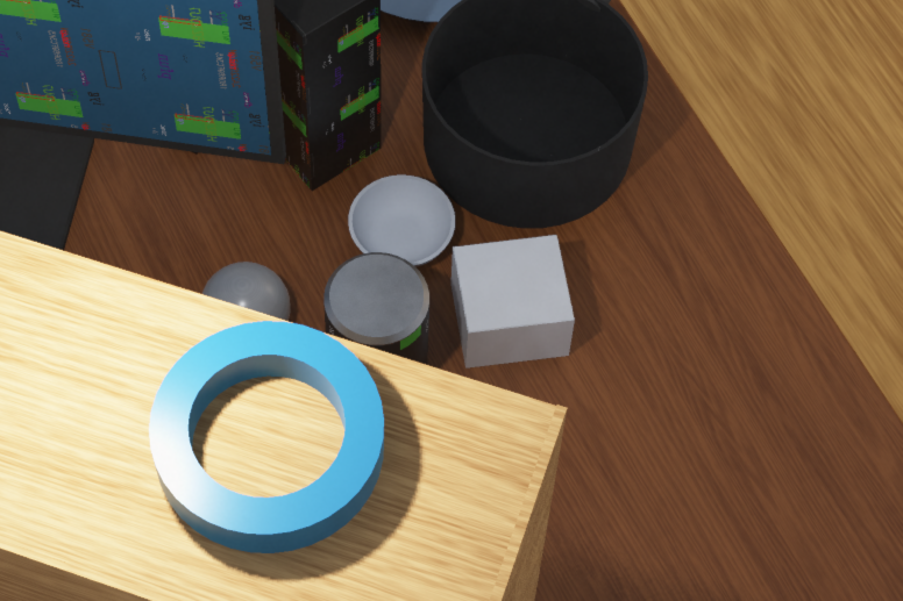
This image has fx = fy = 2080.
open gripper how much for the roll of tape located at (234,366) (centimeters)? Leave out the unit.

11.2

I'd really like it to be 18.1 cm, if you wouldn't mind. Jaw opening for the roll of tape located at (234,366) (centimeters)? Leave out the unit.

11.2

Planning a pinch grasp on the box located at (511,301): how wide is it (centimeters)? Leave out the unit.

8.3

